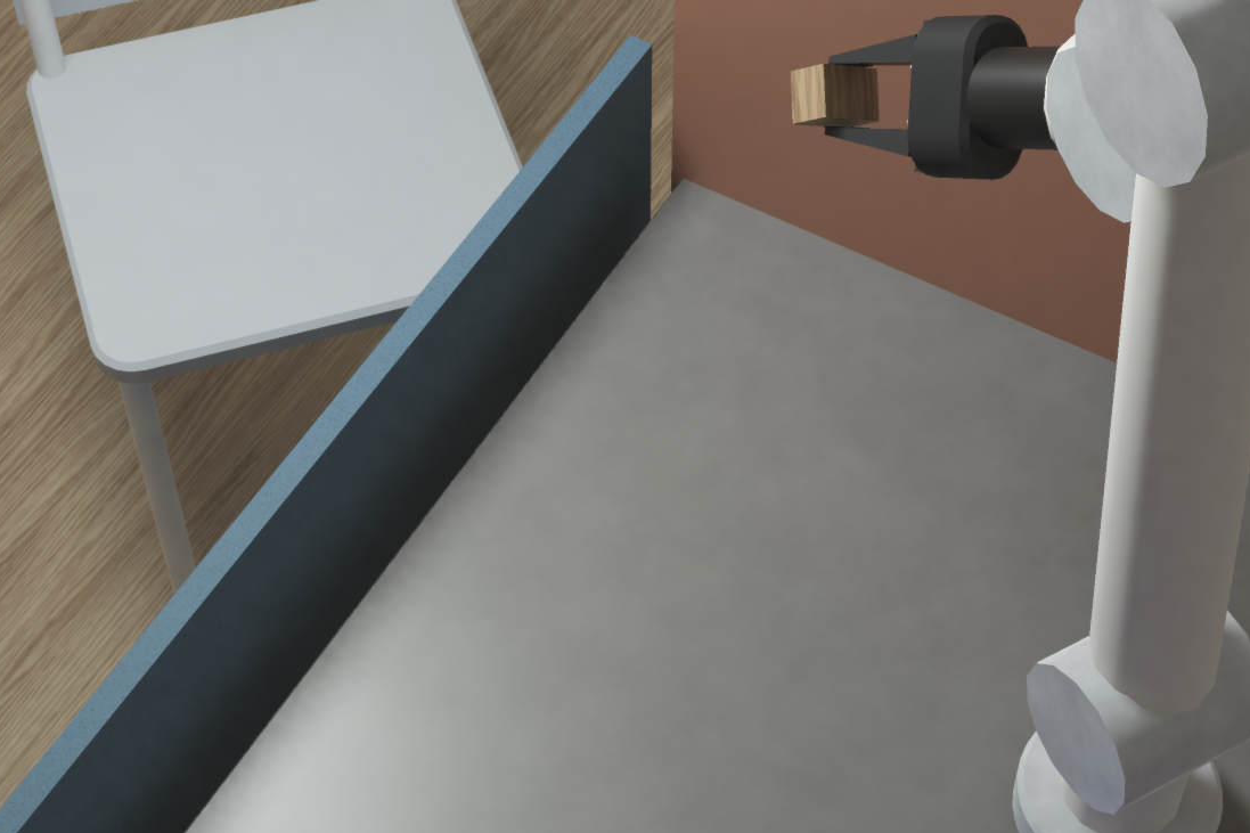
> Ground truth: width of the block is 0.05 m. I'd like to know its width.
0.05 m
